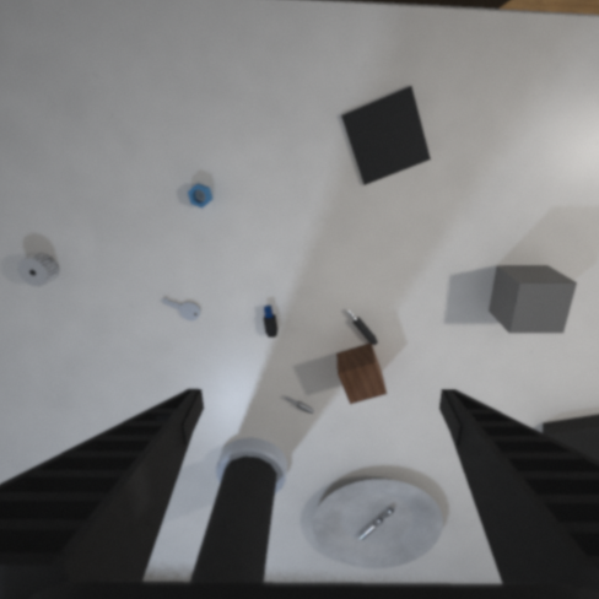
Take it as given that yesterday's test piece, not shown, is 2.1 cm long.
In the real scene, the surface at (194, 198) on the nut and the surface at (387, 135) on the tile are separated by 19 cm, point to point.
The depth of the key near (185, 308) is 42 cm.
